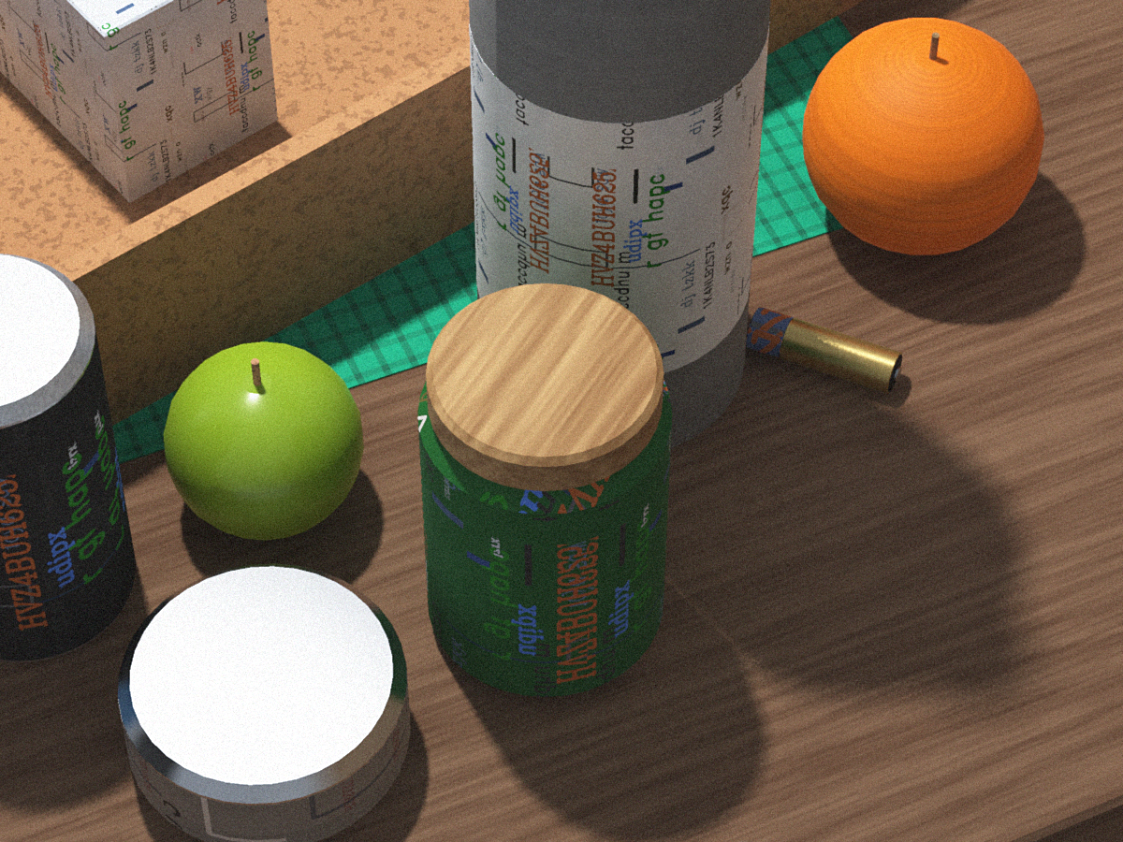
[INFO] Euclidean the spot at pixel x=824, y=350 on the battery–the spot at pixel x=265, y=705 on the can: 232 mm
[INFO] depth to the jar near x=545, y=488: 892 mm
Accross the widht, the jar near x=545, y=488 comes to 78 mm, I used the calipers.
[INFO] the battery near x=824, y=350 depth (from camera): 1147 mm
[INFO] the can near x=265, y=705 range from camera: 1022 mm
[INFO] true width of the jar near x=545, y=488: 78 mm
